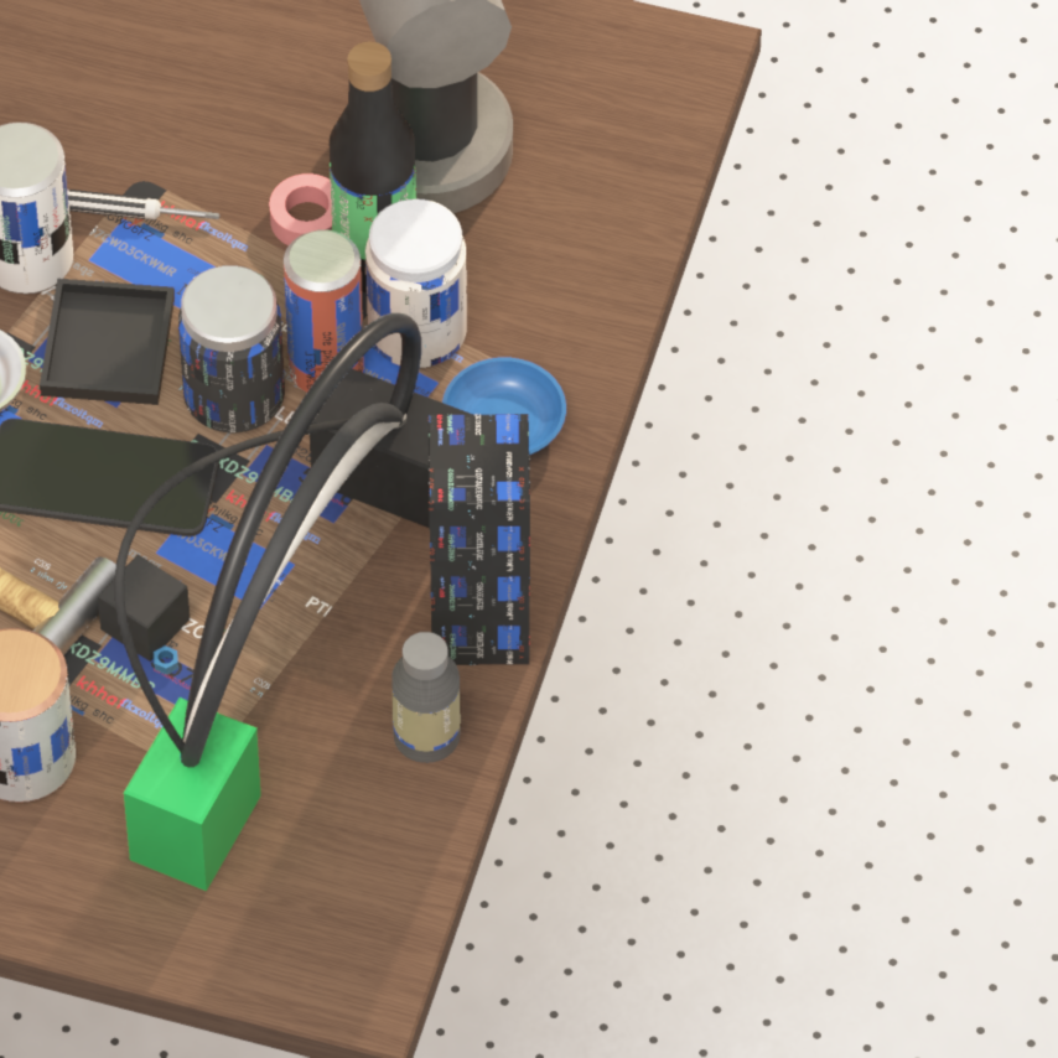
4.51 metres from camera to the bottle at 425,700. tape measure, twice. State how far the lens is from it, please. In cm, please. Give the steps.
Depth = 451.0 cm, as given
No estimate is needed, so the answer is 451.0 cm.
